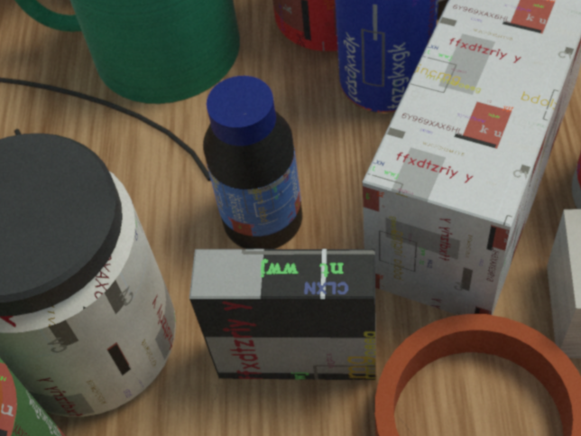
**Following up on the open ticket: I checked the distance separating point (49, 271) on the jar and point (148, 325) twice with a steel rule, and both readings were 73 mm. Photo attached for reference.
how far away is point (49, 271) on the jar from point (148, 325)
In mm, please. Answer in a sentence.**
Measured point to point, point (49, 271) on the jar and point (148, 325) are 73 mm apart.

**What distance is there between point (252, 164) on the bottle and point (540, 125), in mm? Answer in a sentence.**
The Euclidean distance from point (252, 164) on the bottle to point (540, 125) measures 127 mm.

